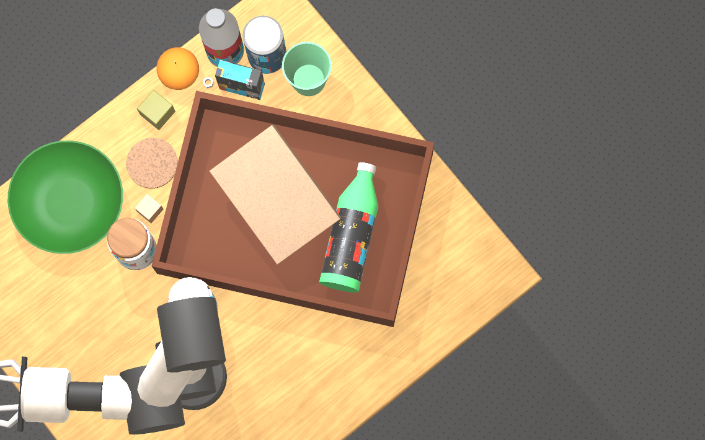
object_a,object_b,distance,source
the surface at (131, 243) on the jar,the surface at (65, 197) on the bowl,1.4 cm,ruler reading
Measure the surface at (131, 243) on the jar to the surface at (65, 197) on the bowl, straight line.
Roughly 20 cm. The 1.4 cm figure must have the wrong number or unit.
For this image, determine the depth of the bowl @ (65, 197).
303 cm
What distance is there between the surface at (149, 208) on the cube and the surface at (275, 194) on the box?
22 cm
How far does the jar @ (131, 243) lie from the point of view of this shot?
290 cm
